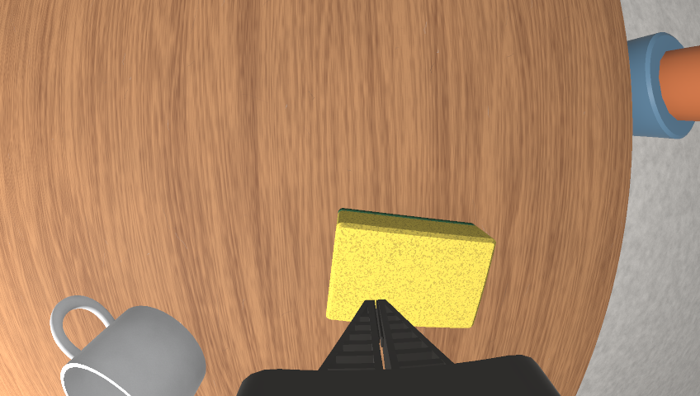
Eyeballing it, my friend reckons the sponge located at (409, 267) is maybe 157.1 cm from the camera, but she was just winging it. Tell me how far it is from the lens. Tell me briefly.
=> Estimated at 16.5 cm.
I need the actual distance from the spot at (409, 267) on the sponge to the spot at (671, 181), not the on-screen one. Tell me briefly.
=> Around 193.2 cm.
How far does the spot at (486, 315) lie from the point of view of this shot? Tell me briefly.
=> 21.2 cm from the camera.
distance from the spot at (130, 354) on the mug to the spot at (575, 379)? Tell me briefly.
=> Estimated: 37.3 cm.
